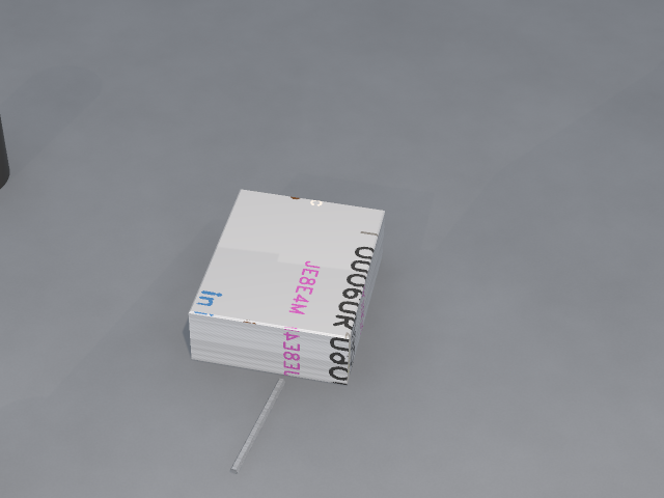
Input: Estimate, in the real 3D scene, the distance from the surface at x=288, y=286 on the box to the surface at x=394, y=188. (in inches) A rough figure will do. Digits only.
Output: 5
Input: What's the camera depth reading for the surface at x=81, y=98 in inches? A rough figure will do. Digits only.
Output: 29
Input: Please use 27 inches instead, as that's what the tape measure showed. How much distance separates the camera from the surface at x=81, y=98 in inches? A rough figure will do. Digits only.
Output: 27
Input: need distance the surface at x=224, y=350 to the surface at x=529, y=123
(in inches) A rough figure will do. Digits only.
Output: 9
